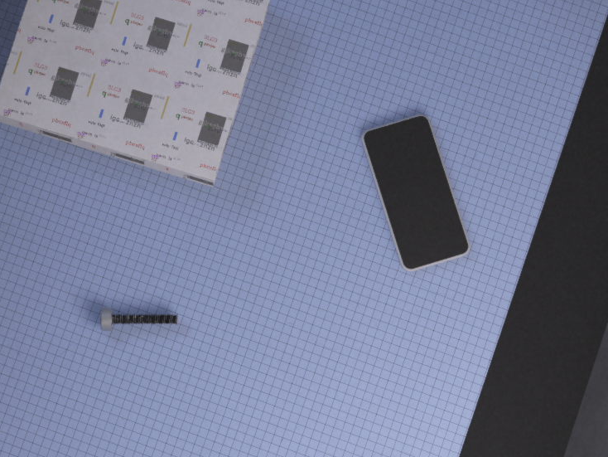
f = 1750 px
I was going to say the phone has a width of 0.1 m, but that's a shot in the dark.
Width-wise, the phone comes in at 0.07 m.
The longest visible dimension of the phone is 0.15 m.
